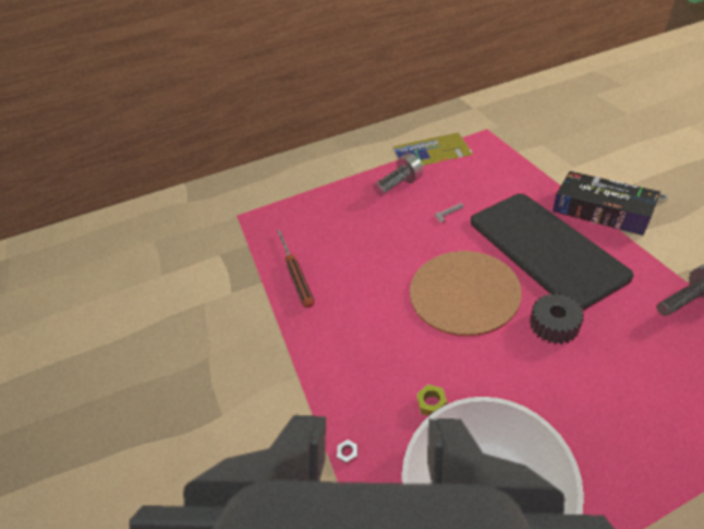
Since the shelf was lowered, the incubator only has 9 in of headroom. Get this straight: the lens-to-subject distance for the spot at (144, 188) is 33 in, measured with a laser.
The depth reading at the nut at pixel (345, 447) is 13 in.
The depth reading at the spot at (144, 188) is 33 in.
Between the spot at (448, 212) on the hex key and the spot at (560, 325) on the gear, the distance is 7 in.
